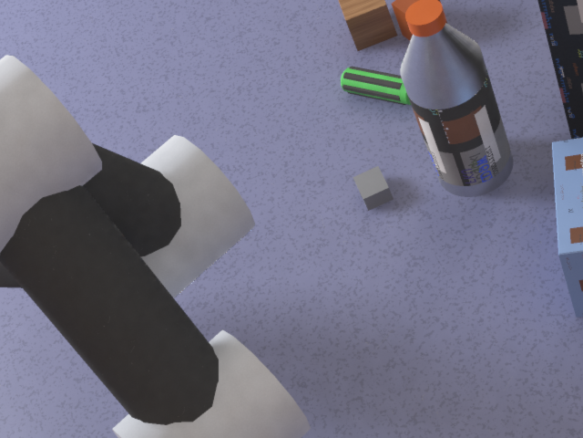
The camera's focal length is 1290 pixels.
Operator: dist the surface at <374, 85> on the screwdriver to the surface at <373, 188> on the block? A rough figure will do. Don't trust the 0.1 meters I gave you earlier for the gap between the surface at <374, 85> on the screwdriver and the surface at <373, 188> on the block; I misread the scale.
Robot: 0.13 meters
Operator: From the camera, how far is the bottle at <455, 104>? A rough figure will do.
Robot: 1.05 meters
